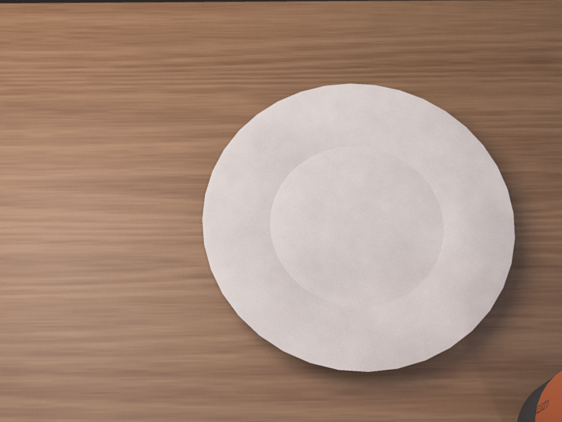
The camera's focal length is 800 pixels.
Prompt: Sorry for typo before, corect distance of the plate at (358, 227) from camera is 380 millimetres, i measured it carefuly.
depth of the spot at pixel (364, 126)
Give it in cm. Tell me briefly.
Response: The spot at pixel (364, 126) sits 39.8cm from the camera.

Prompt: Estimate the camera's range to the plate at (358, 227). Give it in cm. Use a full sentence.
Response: Seen from the camera, the plate at (358, 227) lies at a depth of 38cm.

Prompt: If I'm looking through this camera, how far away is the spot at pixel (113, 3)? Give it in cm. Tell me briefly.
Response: The depth at the spot at pixel (113, 3) is 43.7cm.

